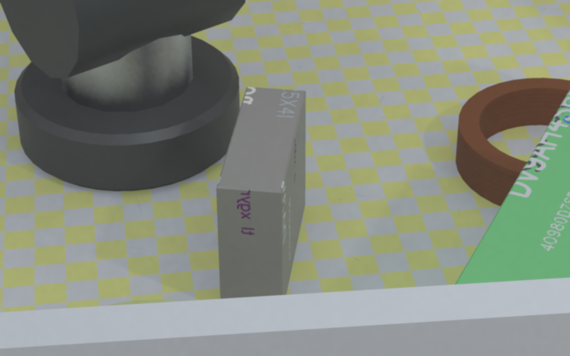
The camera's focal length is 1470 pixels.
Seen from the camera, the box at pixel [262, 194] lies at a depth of 63.9 cm.
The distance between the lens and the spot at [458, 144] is 76.6 cm.
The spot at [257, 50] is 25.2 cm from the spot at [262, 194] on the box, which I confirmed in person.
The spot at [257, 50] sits 87.6 cm from the camera.
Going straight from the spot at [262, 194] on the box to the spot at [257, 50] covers 25.2 cm.
